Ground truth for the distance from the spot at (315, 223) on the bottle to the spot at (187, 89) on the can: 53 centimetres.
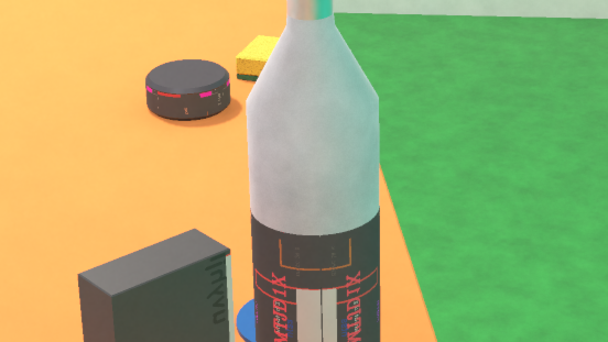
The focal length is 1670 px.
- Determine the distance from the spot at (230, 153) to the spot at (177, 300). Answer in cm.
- 54.6 centimetres
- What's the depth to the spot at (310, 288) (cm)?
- 104.8 centimetres
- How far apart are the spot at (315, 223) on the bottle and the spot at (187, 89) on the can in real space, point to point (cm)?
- 53 centimetres
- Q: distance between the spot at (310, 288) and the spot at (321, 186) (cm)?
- 7.2 centimetres
